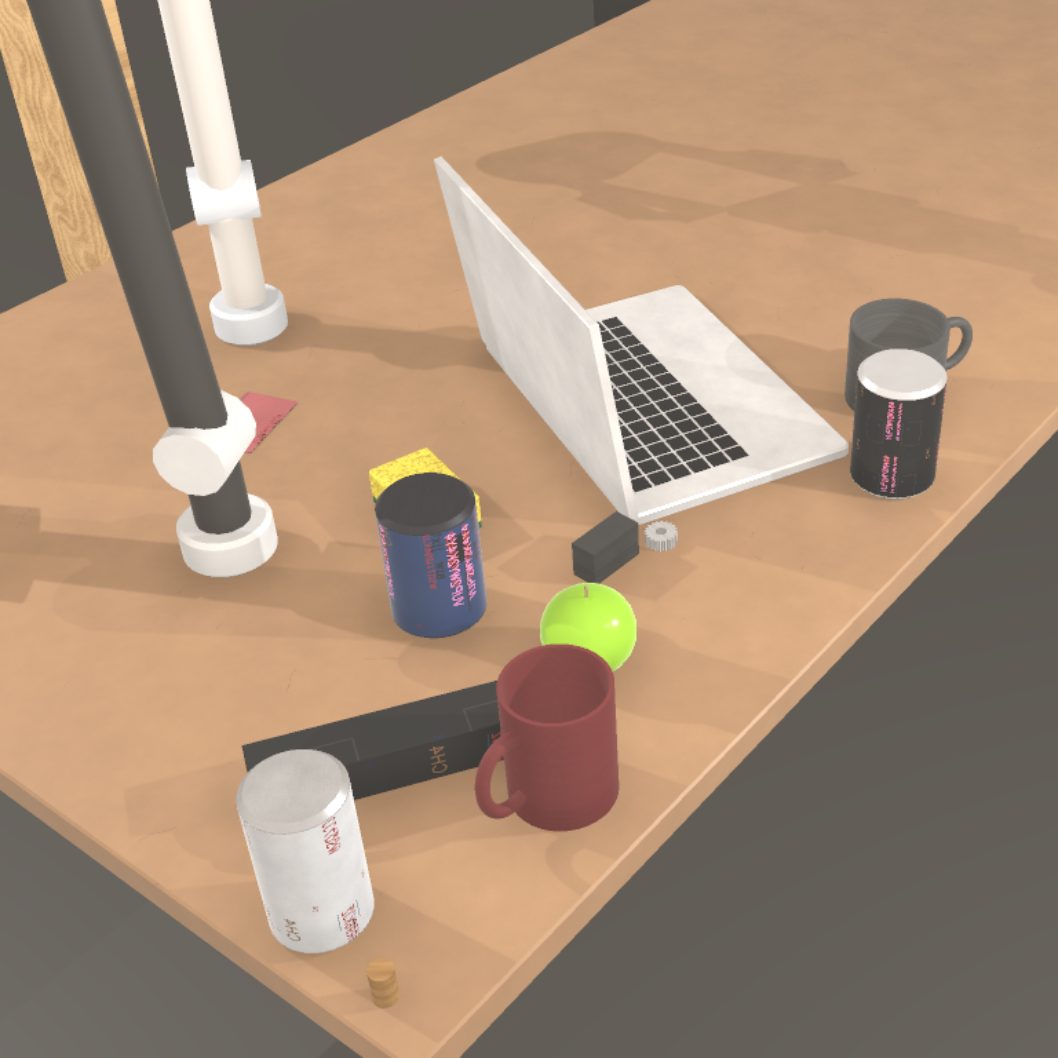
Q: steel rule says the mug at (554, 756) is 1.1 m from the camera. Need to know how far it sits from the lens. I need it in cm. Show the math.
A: Depth: about 110.0 cm (as stated)
Answer: 110.0 cm
